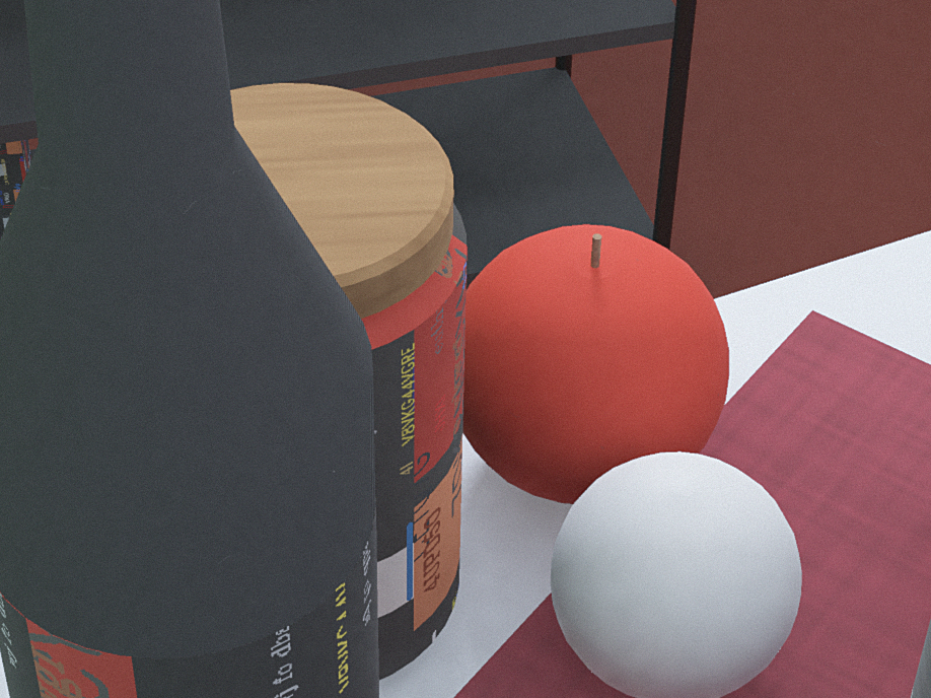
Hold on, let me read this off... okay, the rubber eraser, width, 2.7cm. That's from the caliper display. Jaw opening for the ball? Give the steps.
Distance from the camera ~ 53.9 cm
Endpoints: (587, 489), (765, 667)
Span in pixels = sqrt((765 - 587)**2 + (667 - 489)**2) = 252 px
Focal length ~ 2110 px
Actual span = distance from the camera * span in pixels / focal length = 53.9 * 252 / 2110 = 6.4 cm
